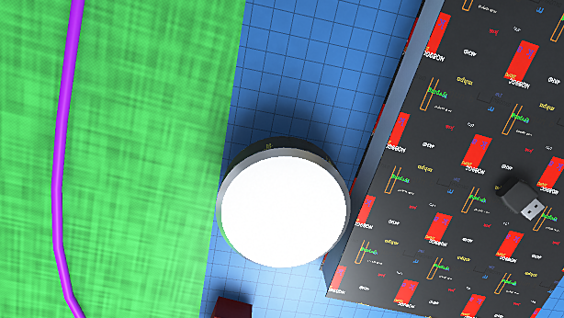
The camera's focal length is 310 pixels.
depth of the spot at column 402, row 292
Estimated at 0.224 metres.
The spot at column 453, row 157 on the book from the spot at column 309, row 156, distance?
Around 0.089 metres.
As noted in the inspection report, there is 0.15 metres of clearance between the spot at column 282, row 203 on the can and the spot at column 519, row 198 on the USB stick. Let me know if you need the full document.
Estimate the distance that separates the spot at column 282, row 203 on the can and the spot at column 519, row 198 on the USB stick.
0.15 metres
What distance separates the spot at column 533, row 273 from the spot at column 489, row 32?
0.177 metres
